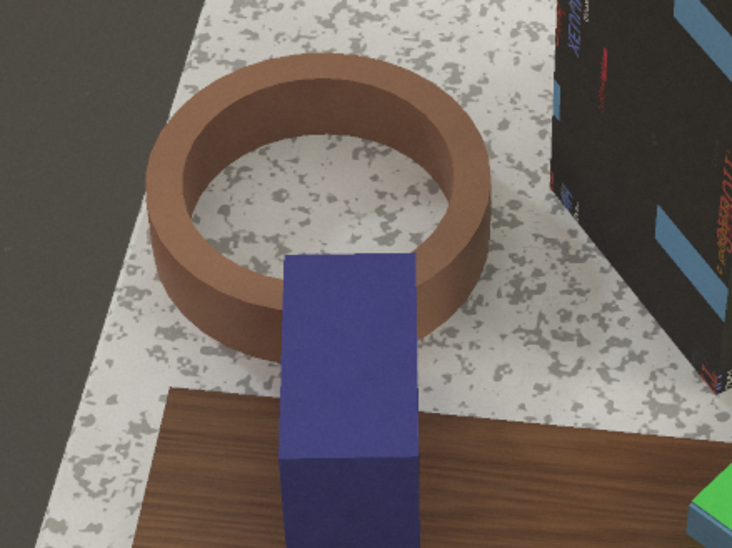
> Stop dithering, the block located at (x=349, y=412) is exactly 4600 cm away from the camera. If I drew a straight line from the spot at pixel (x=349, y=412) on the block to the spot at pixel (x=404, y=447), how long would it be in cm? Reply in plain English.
Estimated: 1.7 cm.
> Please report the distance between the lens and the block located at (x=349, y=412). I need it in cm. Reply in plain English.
About 70 cm, going by the photo. Is 4600 cm a typo?
